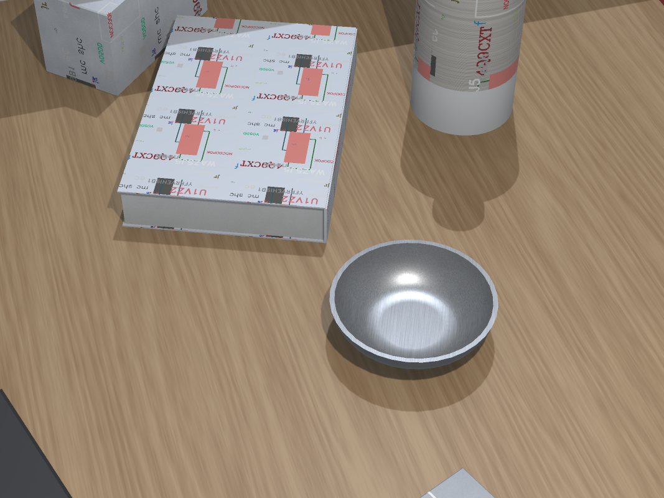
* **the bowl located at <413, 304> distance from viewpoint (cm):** 83.9
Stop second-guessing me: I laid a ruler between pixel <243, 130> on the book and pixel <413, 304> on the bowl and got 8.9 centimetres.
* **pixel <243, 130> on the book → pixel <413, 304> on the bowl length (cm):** 8.9
